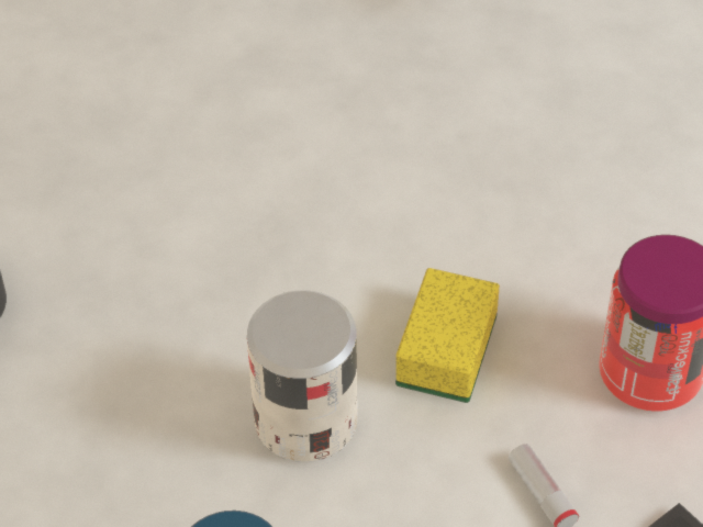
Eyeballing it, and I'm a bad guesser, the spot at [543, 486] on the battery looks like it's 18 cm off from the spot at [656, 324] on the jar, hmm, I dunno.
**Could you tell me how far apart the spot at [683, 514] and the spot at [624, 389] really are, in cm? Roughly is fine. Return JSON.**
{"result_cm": 10}

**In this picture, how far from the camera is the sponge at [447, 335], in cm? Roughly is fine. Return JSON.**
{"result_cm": 129}

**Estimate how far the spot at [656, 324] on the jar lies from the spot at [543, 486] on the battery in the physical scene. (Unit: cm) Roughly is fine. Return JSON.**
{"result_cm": 14}

